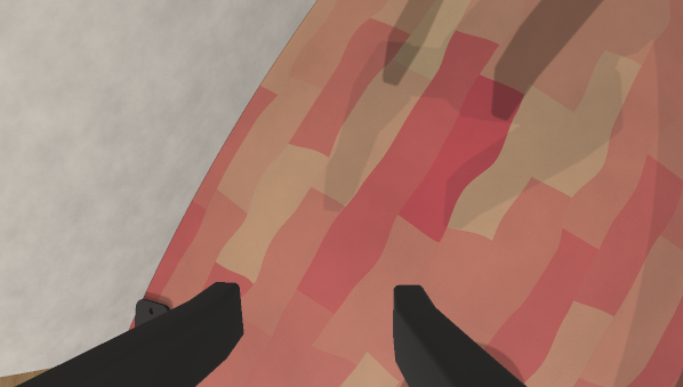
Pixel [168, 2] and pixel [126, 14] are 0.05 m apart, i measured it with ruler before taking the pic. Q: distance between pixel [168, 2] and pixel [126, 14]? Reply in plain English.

The straight-line distance between pixel [168, 2] and pixel [126, 14] is 0.05 m.

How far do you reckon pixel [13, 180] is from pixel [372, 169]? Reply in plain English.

Measured point to point, pixel [13, 180] and pixel [372, 169] are 0.364 m apart.

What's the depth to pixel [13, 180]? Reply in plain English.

Pixel [13, 180] has a depth from the camera of 0.347 m.

